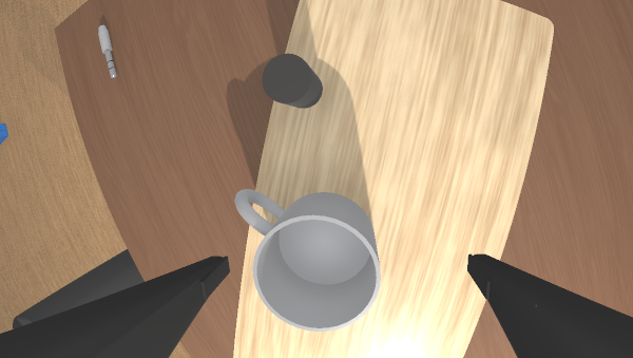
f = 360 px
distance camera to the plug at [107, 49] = 31 cm.
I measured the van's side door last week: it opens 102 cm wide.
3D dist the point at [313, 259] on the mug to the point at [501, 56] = 25 cm.
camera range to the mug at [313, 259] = 32 cm.
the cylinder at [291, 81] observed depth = 22 cm.
